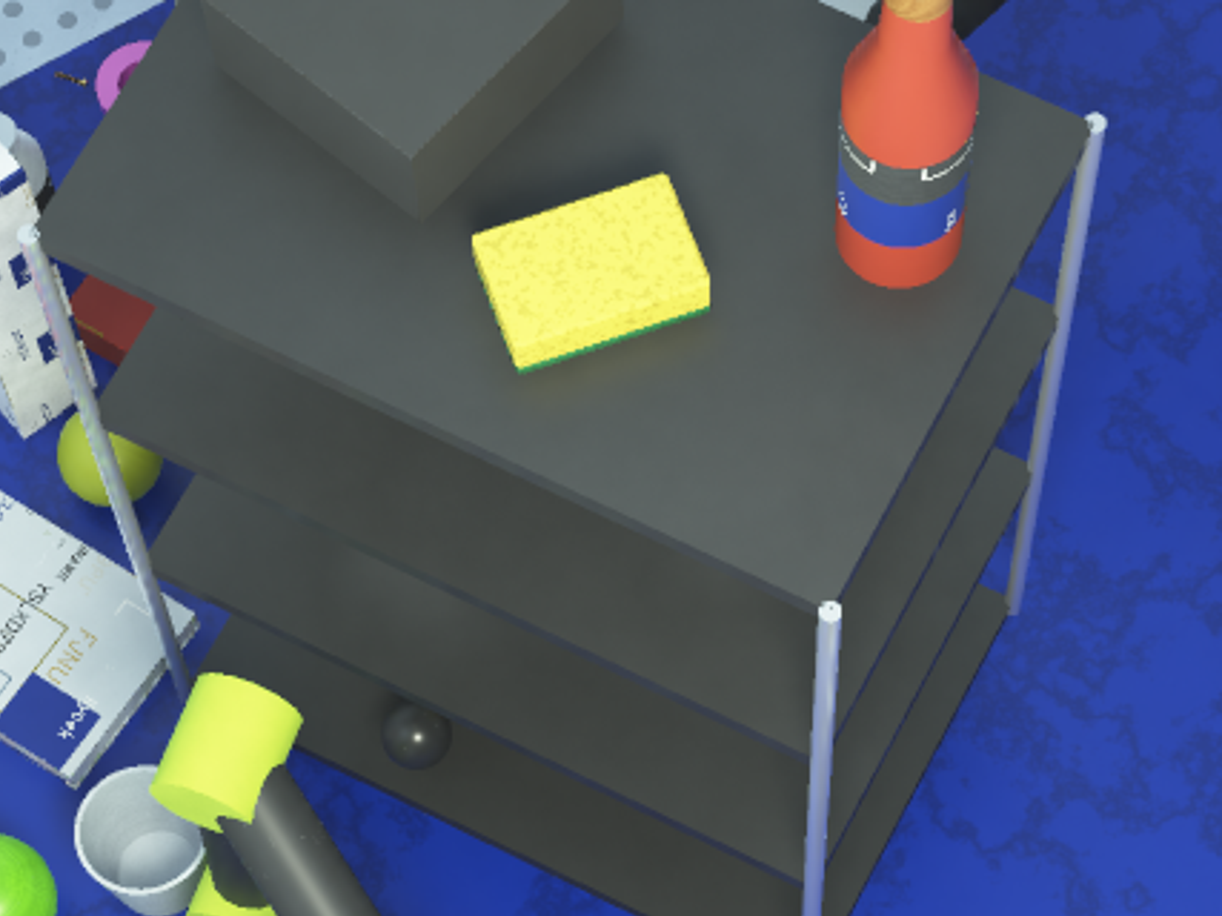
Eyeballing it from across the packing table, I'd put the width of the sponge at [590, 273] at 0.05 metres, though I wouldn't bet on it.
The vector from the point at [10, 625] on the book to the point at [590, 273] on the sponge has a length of 0.72 metres.
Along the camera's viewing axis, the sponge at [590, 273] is 1.84 metres out.
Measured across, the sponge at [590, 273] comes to 0.07 metres.
